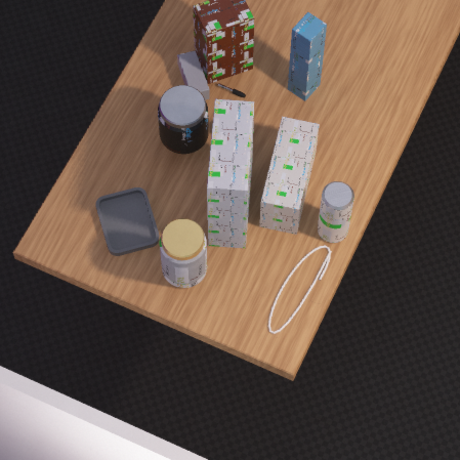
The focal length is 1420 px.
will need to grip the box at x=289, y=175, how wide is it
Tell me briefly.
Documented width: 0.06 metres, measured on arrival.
0.06 metres wide.
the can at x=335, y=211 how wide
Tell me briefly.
0.05 metres
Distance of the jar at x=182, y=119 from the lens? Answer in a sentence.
The camera is 2.1 metres from the jar at x=182, y=119.
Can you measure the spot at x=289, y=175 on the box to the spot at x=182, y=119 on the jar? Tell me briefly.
Straight line: 0.18 metres.
